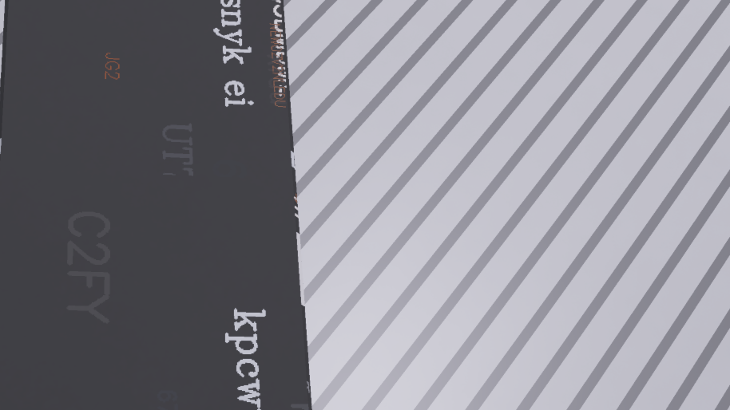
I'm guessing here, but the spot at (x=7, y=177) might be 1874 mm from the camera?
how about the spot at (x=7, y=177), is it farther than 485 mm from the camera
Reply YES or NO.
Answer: NO
